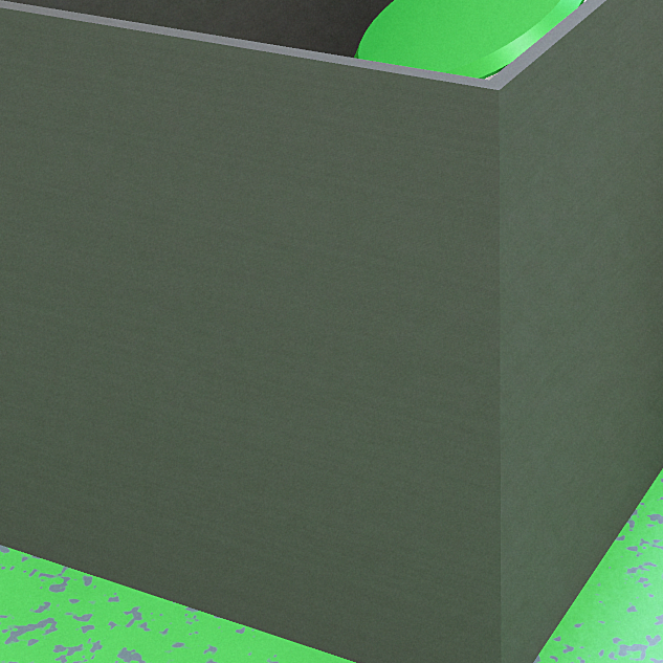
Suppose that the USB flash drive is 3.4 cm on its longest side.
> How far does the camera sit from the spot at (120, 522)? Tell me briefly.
The spot at (120, 522) has a depth from the camera of 47.3 cm.
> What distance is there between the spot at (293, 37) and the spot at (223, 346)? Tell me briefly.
From the spot at (293, 37) to the spot at (223, 346) it is 26.4 cm.
